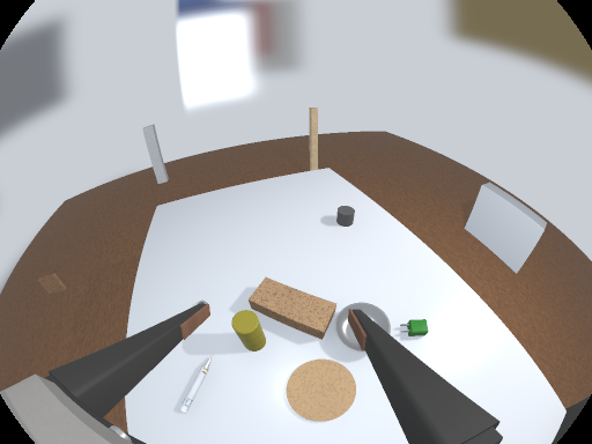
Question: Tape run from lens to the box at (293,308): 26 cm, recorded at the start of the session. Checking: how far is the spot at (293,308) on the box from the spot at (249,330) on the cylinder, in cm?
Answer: 7.5 cm

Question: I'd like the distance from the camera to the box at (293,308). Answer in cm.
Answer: 26 cm

